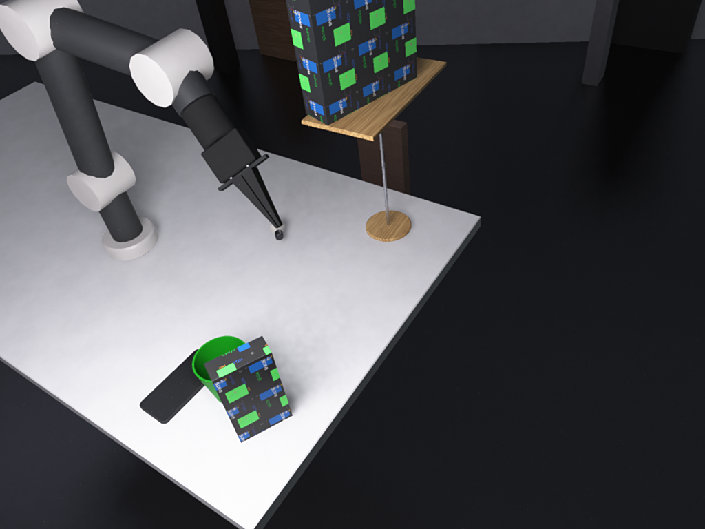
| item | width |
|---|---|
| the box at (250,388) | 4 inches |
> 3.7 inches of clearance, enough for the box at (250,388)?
no
